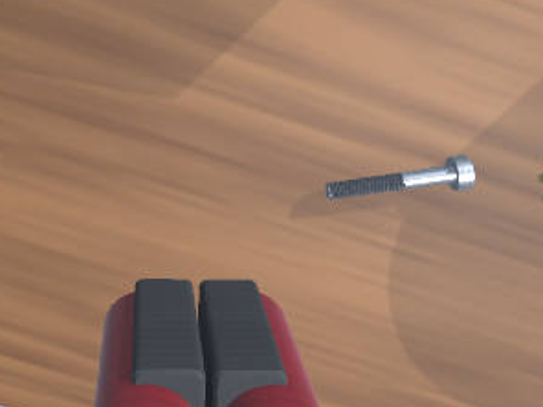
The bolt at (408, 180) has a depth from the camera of 19.5 cm.
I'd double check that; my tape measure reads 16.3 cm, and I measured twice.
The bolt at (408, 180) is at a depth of 16.3 cm.
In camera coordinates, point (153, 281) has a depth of 8.2 cm.
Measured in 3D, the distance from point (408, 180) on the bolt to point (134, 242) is 6.6 cm.
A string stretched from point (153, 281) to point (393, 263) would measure 10.4 cm.
